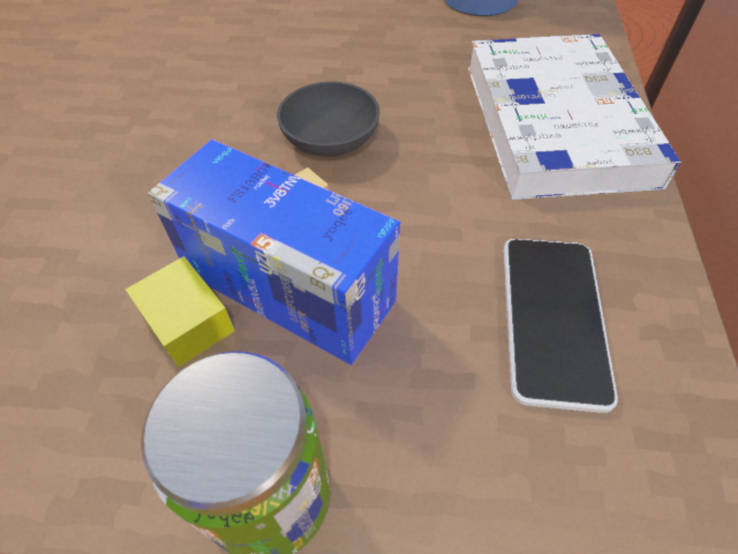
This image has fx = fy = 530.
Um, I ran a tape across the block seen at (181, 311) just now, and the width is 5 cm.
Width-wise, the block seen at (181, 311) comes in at 5 cm.
